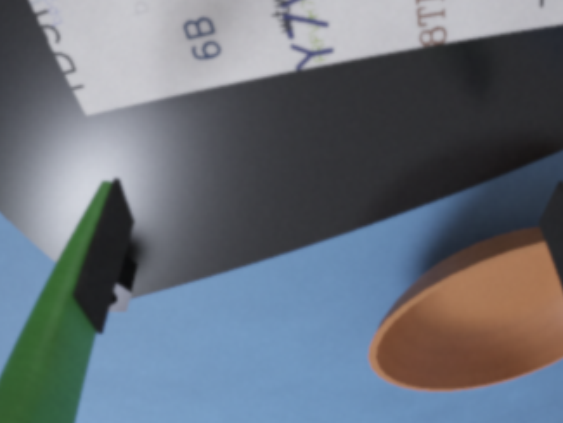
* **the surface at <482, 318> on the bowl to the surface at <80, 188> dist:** 17.5cm
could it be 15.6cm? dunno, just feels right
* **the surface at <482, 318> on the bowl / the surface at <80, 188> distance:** 17.5cm
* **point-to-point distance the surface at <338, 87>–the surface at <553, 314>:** 15.8cm
